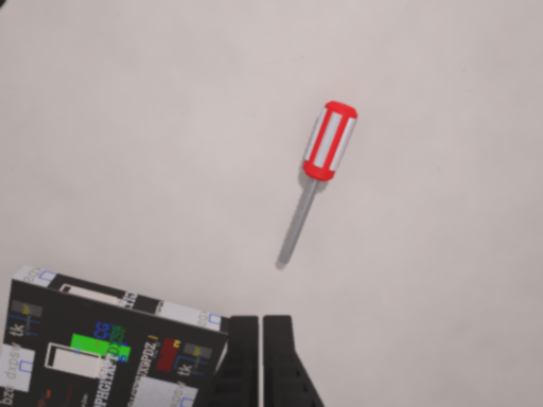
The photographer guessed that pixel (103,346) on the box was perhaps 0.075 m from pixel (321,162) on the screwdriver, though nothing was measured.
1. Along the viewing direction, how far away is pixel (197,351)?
0.335 m.
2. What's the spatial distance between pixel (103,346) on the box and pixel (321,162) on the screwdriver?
0.215 m.
